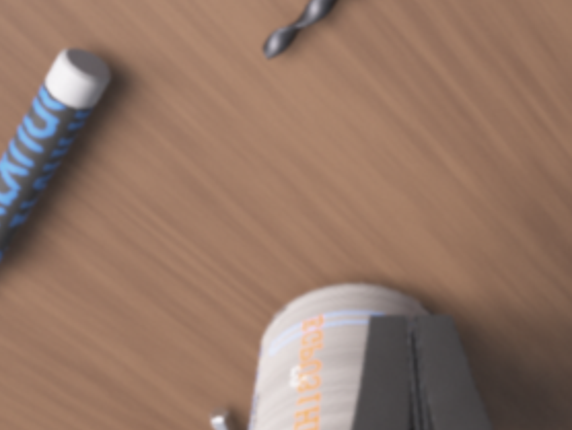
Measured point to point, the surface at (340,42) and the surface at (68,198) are 9.8 cm apart.
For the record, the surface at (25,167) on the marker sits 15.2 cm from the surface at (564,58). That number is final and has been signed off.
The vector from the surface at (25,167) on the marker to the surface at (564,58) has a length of 15.2 cm.
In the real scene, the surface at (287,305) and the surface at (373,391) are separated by 11.5 cm, point to point.
